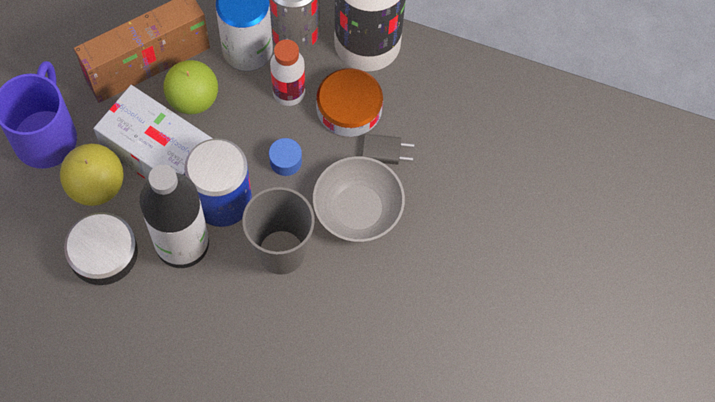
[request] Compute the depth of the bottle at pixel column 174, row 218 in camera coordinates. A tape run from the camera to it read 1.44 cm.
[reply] About 1.44 m, going by the photo. Is 1.44 cm a typo?
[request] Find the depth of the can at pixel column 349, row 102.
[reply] The depth is 1.64 m.
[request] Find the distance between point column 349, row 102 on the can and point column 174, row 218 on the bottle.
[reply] Estimated: 0.31 m.
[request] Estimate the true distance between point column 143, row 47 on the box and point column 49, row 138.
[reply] Just about 0.16 m.
